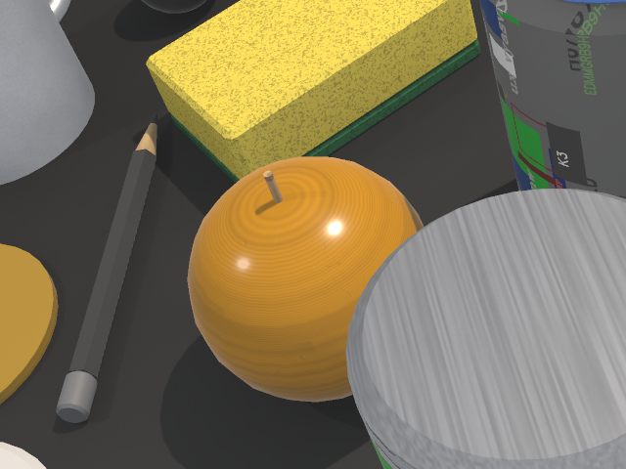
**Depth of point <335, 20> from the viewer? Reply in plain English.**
Point <335, 20> sits 420 mm from the camera.

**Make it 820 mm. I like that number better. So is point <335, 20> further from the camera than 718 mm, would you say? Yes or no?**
no

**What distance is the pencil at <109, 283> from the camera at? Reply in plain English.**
Seen from the camera, the pencil at <109, 283> lies at a depth of 392 mm.

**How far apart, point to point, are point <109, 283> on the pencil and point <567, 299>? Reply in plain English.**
The straight-line distance between point <109, 283> on the pencil and point <567, 299> is 231 mm.

